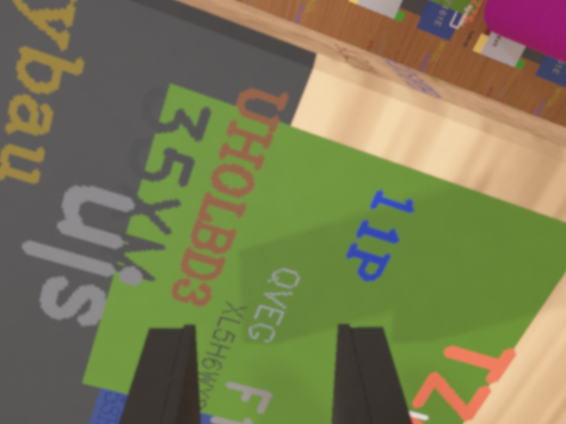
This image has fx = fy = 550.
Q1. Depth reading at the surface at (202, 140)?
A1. 84 millimetres

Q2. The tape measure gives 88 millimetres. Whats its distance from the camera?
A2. 88 millimetres

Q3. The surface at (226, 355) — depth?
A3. 108 millimetres

